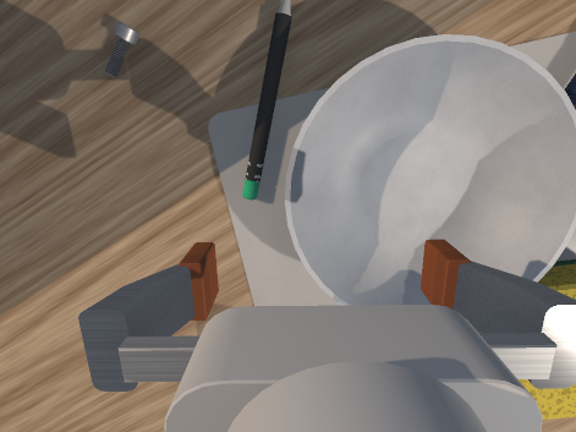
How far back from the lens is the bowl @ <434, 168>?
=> 21.8 centimetres, roughly.
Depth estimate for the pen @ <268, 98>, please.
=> It's about 20.6 centimetres away.
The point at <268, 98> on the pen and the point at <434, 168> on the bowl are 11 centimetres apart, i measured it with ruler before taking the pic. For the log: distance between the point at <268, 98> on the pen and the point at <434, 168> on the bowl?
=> 11 centimetres, going by the figure you gave.
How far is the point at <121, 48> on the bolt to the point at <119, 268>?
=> 14.2 centimetres
